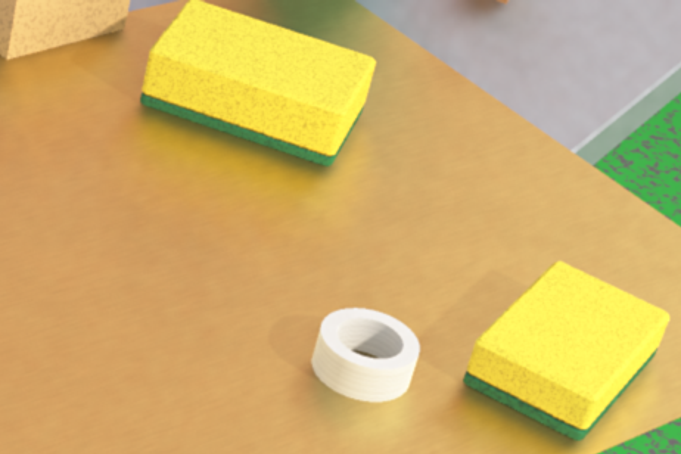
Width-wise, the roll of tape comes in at 4.6 centimetres.
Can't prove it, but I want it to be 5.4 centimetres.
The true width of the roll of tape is 4.6 centimetres.
